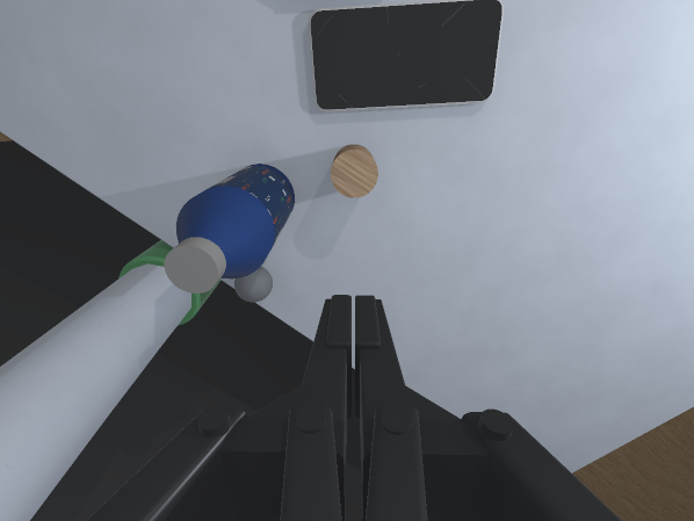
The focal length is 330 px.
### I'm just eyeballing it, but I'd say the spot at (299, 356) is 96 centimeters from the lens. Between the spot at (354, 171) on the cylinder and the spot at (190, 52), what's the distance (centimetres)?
17.6

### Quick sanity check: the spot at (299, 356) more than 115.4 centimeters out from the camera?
No

